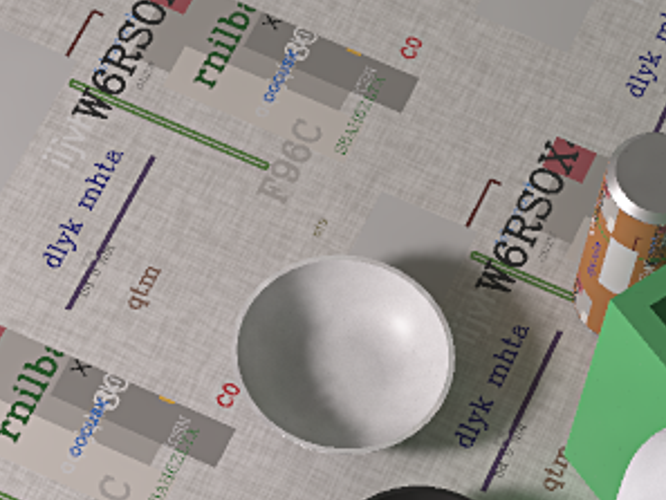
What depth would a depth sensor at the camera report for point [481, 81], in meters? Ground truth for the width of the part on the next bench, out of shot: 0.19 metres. 1.96
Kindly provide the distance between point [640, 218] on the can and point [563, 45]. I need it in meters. 0.22
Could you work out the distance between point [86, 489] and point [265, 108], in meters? 0.25
